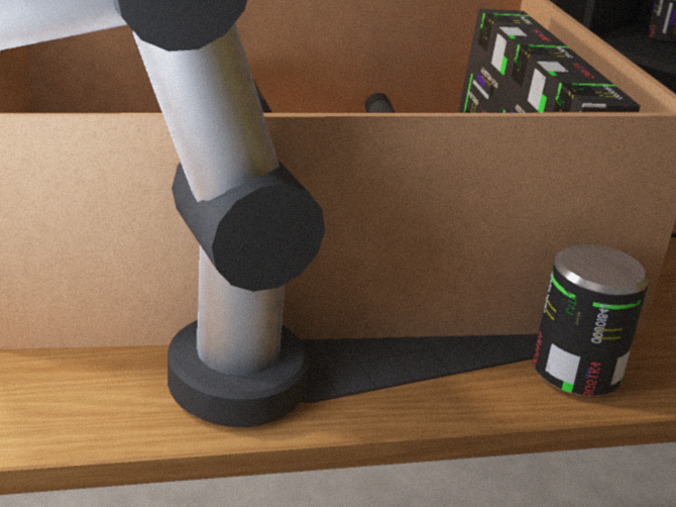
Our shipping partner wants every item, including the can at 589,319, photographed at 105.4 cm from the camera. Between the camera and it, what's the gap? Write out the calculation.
True size ≈ 12.6 cm
Edges: (570, 394), (607, 247)
Size in pixels = √((607 - 570)² + (394 - 247)²) = 152 px
Focal length ≈ 970 px
Distance from the camera = focal length × true size / size in pixels = 970 × 12.6 / 152 = 80.4 cm
